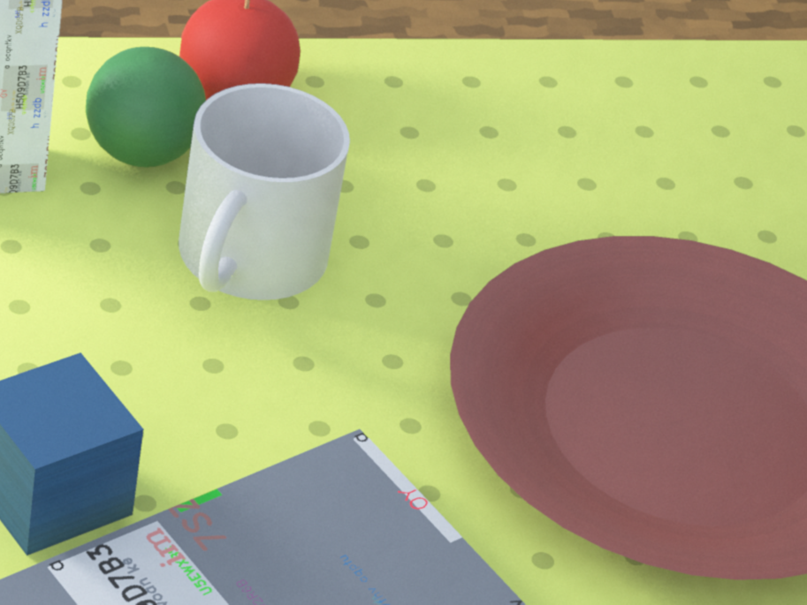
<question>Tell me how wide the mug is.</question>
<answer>0.08 m</answer>
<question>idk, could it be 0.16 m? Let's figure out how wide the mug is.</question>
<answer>0.08 m</answer>
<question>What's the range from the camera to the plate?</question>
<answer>1.44 m</answer>
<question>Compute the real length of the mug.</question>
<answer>0.12 m</answer>
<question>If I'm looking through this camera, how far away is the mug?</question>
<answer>1.43 m</answer>
